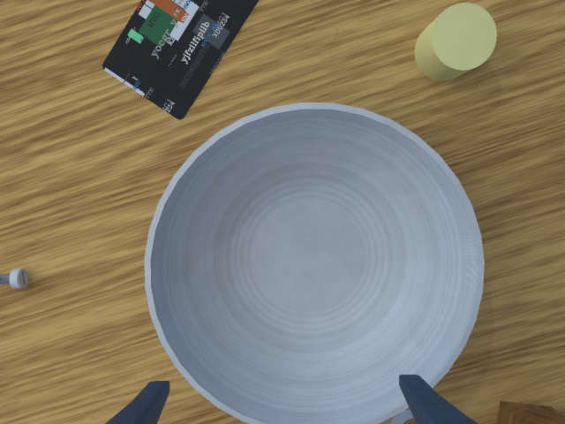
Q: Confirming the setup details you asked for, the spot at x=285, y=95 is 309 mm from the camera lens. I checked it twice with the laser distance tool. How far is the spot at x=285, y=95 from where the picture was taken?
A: 309 mm
